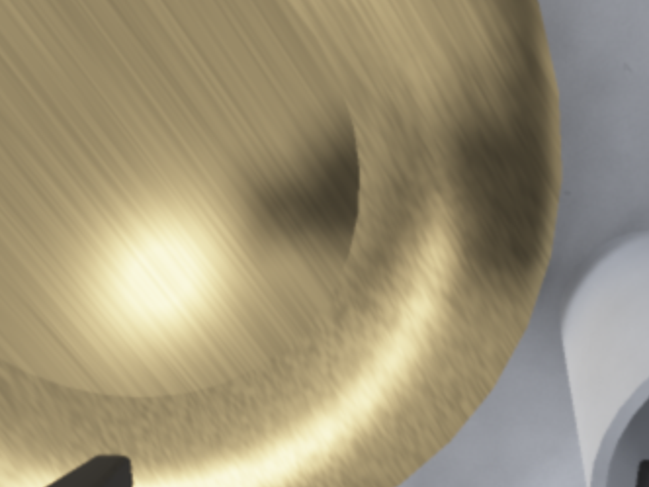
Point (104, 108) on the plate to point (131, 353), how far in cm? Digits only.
7.3
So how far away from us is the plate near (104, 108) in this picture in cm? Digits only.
18.4
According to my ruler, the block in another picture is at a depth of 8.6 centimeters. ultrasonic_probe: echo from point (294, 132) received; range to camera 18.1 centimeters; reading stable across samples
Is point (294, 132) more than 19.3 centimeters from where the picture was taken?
No
